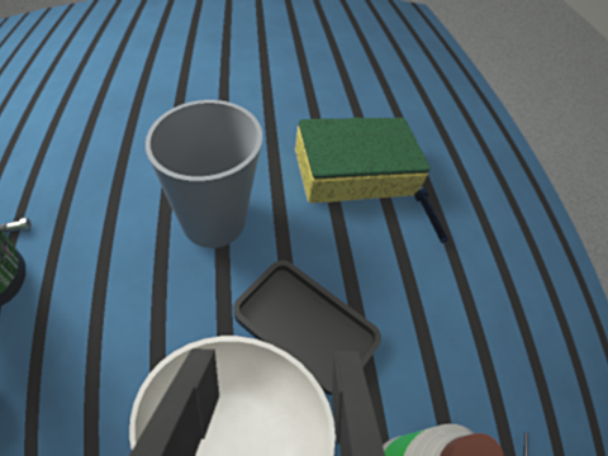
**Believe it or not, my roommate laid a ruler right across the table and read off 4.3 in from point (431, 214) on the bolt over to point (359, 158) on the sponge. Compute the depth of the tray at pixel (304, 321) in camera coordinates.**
14.3 in.

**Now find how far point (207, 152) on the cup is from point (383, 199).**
I get 8.4 in.

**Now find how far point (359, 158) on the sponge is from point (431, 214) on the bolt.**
Based on your figure, 4.3 in.

